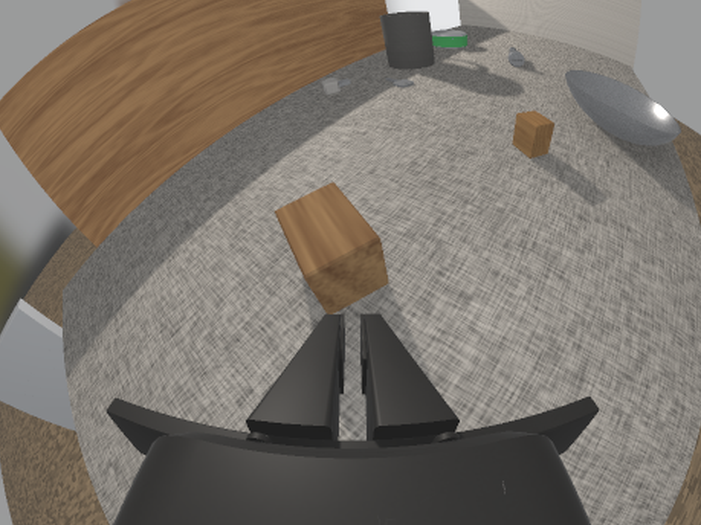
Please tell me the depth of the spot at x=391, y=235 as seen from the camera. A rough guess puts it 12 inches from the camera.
7.1 inches.
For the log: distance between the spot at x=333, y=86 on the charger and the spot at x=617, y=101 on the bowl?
16.9 inches.
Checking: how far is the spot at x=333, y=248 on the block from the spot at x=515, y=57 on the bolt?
19.6 inches.
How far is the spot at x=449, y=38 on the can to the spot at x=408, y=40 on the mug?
7.2 inches.
